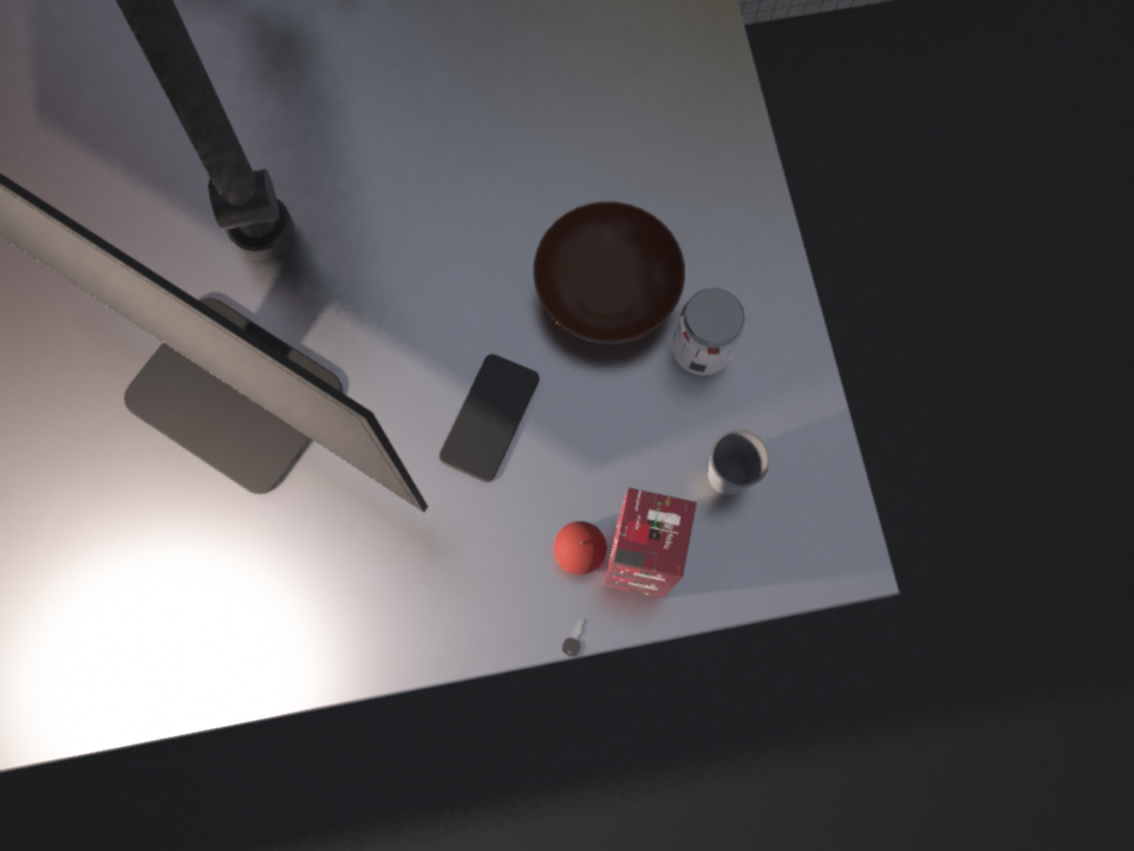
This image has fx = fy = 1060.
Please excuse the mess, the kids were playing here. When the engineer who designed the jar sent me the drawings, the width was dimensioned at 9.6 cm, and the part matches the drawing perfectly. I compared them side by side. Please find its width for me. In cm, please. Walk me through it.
True size = 9.6 cm (given)
So the width is 9.6 cm.
